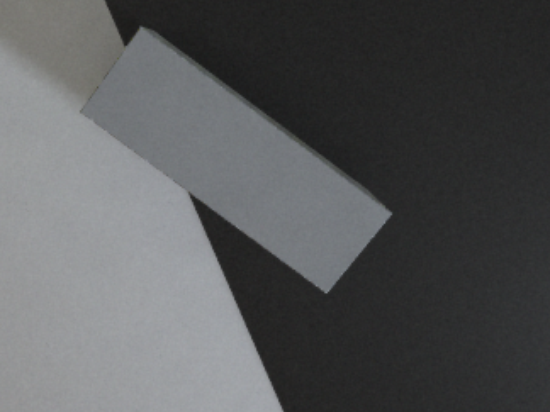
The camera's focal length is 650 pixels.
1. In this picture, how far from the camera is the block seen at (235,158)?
31.7 centimetres
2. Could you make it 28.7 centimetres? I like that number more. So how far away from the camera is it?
31.7 centimetres
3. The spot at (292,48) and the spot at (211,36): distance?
4.6 centimetres
